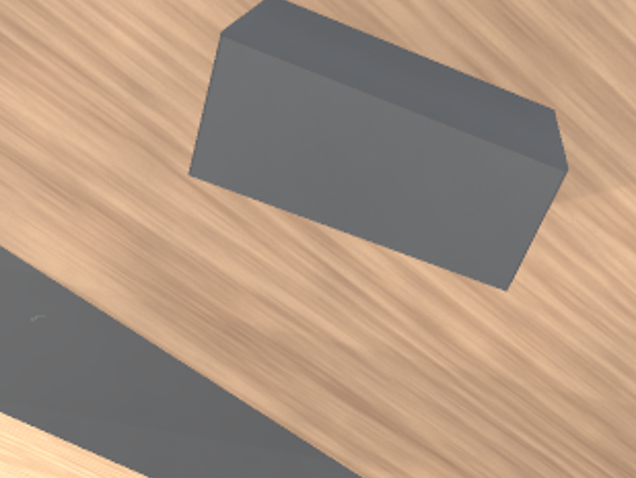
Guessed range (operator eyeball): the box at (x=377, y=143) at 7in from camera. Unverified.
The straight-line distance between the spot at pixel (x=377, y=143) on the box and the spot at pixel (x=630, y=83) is 3.6in.
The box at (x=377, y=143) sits 8.1in from the camera.
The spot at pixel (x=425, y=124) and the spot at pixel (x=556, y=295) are 4.2in apart.
